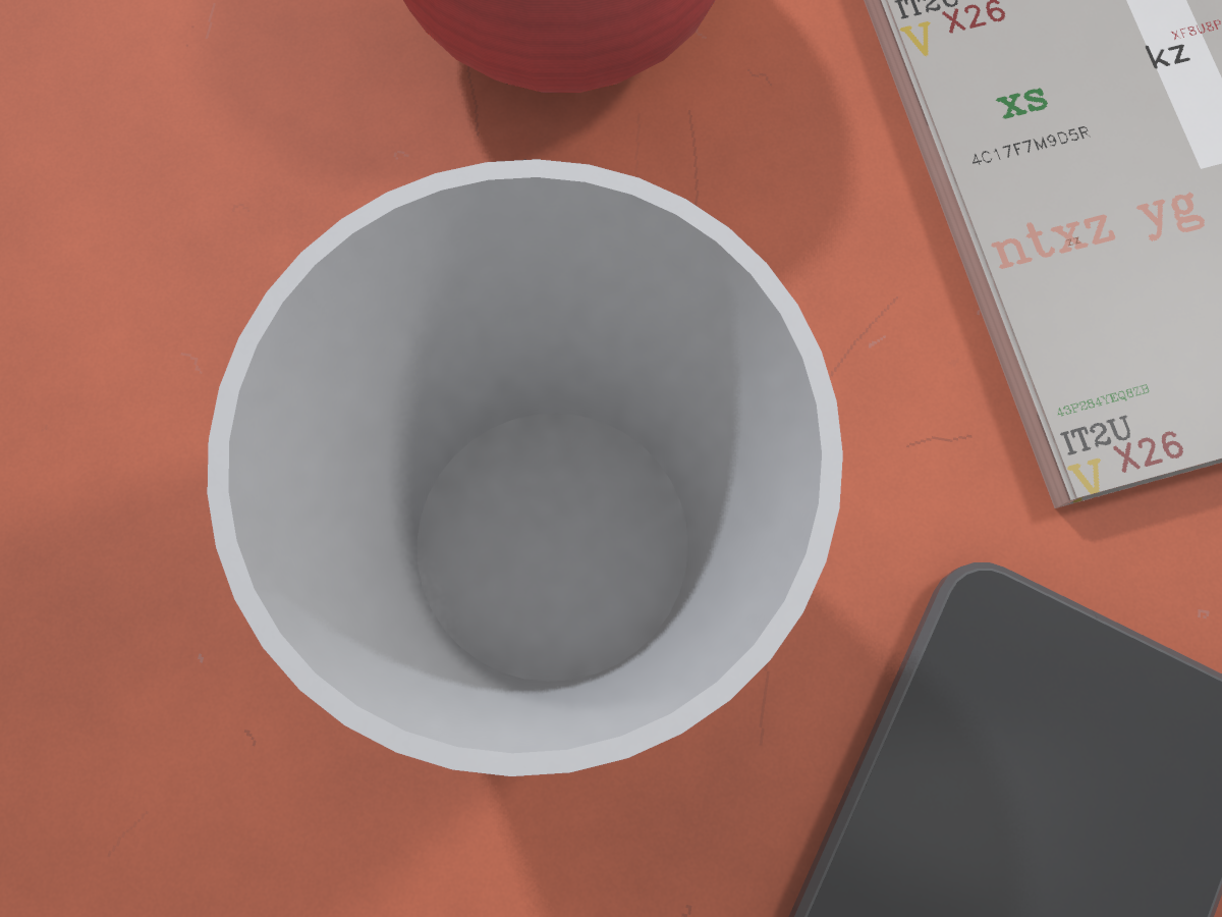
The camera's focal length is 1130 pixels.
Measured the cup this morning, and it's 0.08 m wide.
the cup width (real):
0.08 m
